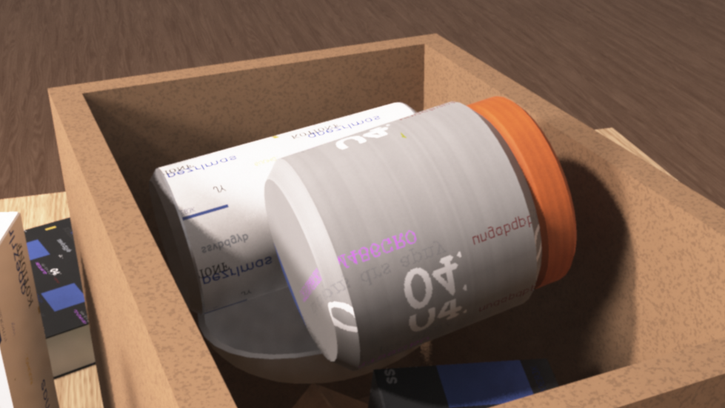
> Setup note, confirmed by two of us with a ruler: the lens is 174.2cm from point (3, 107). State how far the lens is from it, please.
174.2cm
